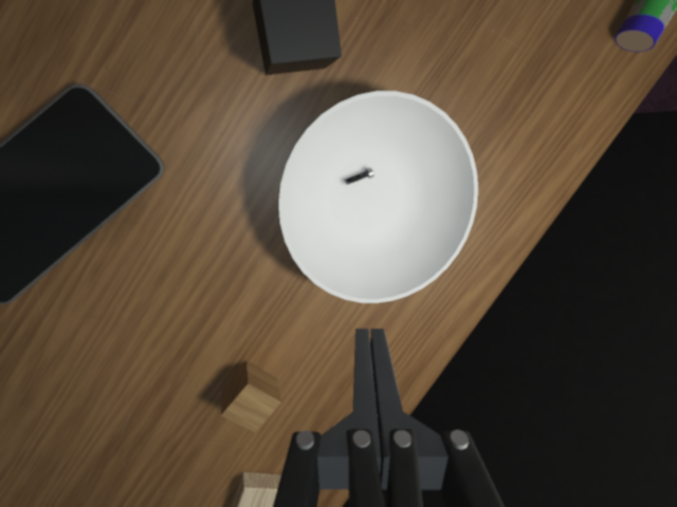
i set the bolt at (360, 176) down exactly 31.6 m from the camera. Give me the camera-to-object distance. About 31.6 cm, going by the photo. Is 31.6 m a typo?
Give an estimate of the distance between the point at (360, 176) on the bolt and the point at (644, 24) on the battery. About 28.5 cm apart.
